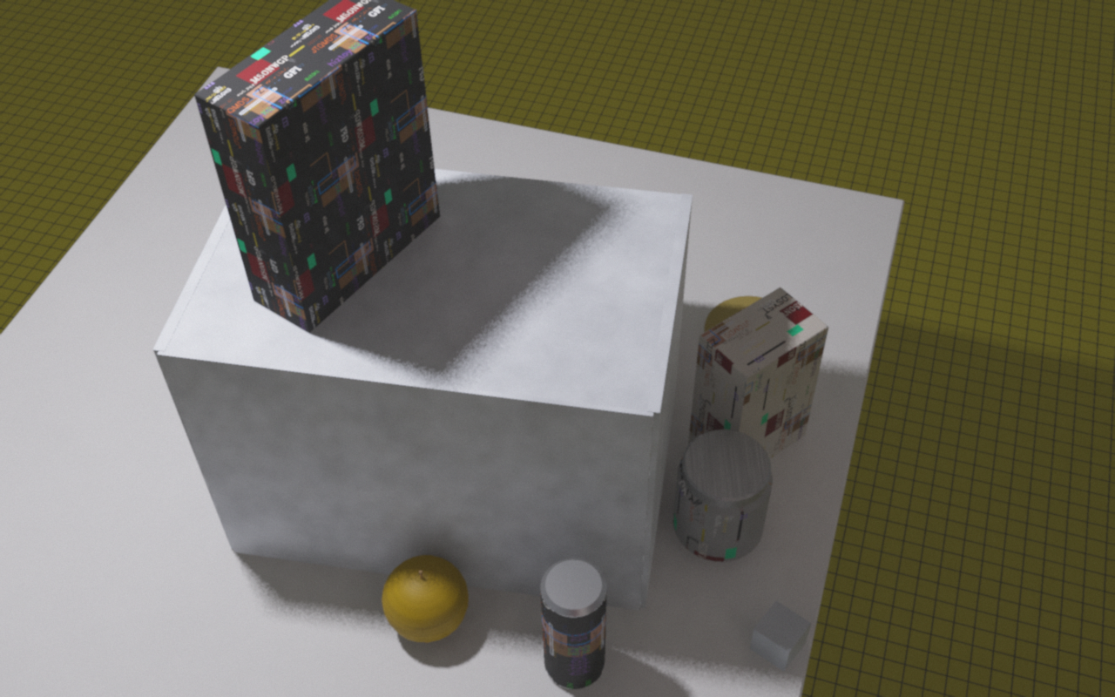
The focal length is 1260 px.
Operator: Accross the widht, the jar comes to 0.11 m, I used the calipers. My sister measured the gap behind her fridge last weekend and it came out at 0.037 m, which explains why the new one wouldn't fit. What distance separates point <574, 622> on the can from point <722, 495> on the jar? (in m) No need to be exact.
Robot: 0.25 m.
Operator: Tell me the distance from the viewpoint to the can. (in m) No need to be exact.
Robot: 1.34 m.
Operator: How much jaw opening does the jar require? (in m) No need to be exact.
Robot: 0.11 m.
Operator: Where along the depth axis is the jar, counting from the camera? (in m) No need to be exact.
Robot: 1.48 m.
